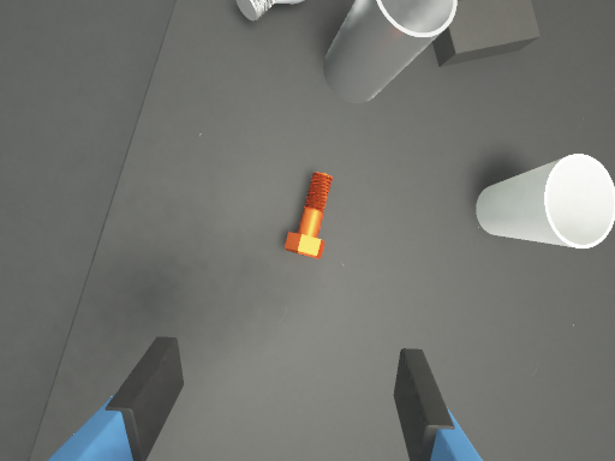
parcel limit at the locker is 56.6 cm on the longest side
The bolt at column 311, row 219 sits 28.8 cm from the camera.
